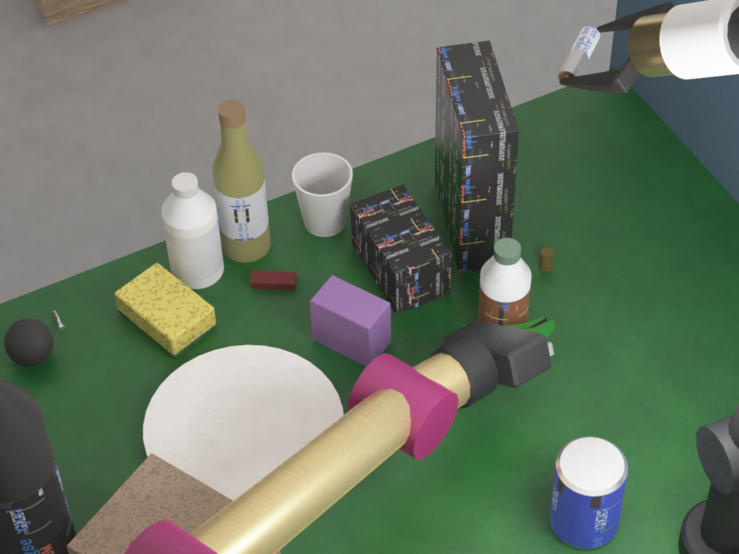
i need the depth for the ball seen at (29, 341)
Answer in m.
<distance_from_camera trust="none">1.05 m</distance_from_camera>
1.94 m.

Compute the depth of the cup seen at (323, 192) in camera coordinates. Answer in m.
2.12 m.

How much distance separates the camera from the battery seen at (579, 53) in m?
1.75 m.

